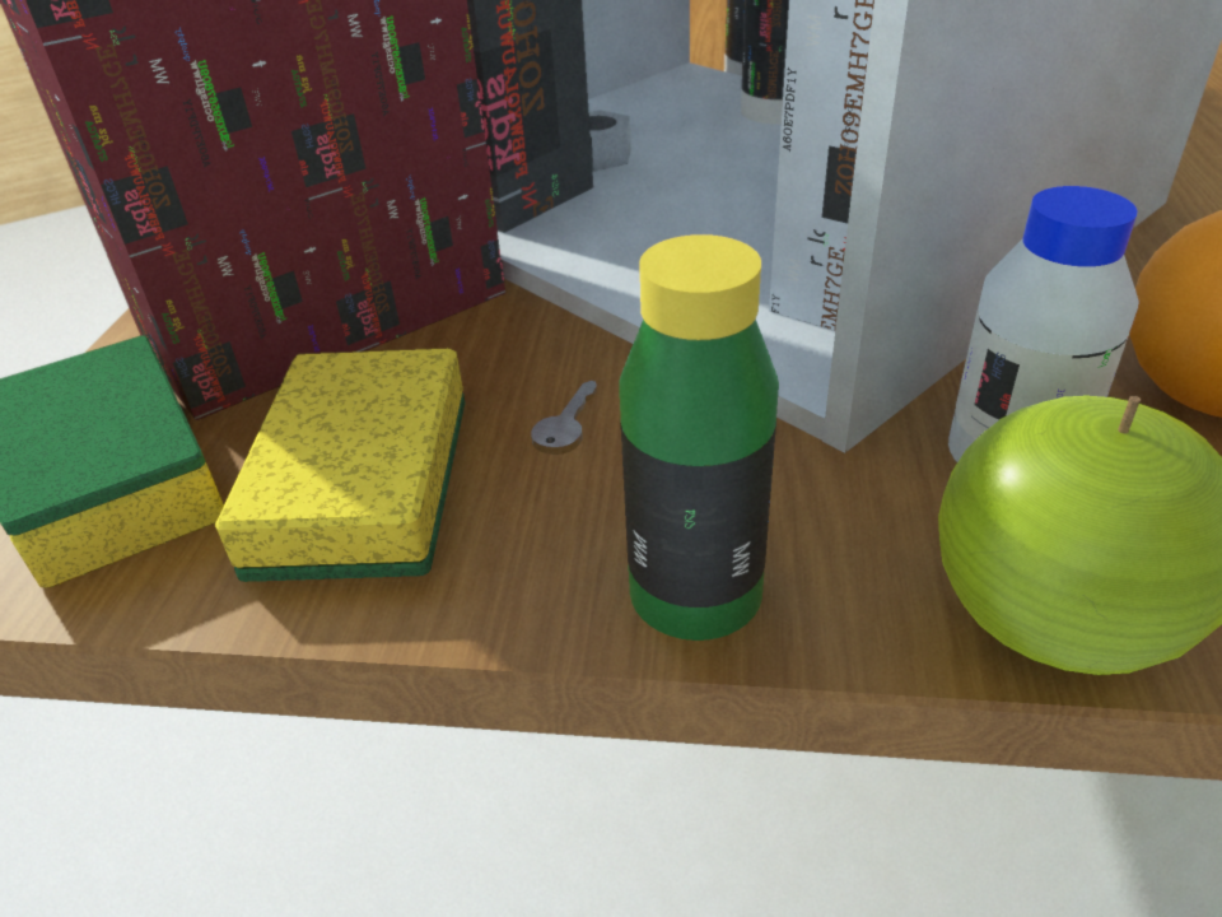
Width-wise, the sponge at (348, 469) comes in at 72 mm.
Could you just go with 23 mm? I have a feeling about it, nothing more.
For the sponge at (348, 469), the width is 72 mm.
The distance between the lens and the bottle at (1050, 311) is 294 mm.
